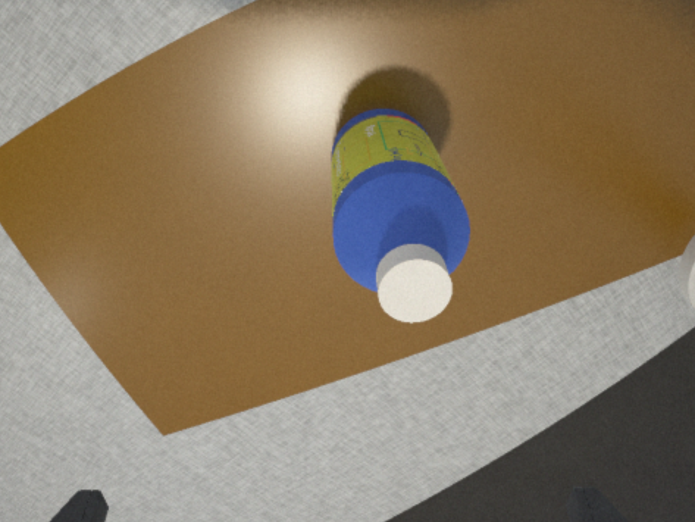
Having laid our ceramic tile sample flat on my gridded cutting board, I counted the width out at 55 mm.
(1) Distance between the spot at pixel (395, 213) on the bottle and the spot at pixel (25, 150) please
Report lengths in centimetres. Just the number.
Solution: 26.7
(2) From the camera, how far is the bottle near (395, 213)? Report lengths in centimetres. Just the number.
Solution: 25.1
